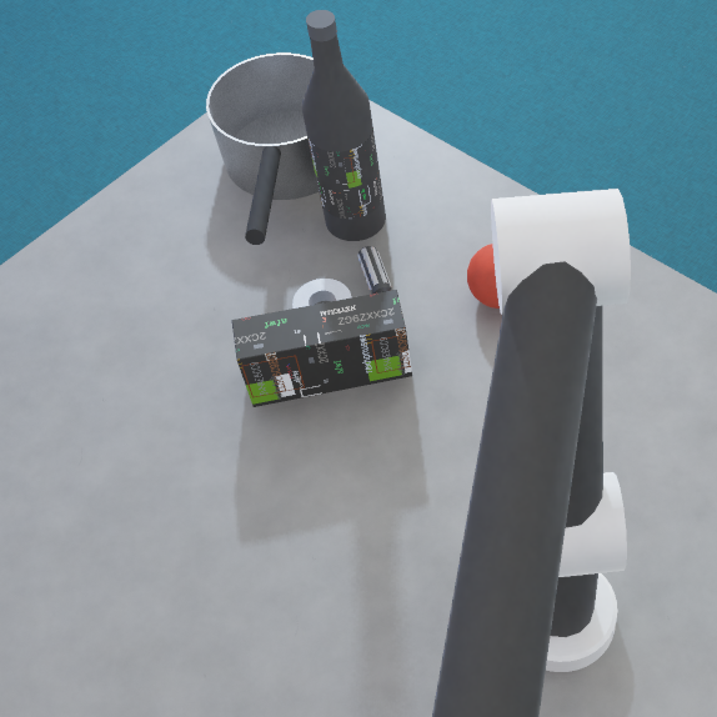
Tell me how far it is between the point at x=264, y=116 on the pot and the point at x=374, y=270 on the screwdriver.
roughly 0.33 meters

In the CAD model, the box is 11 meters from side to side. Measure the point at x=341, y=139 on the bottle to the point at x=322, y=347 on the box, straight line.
Straight line: 0.24 meters.

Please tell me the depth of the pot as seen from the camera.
Looks like 1.55 meters.

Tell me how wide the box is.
Roughly 0.1 meters. The 11 meters figure must have the wrong number or unit.

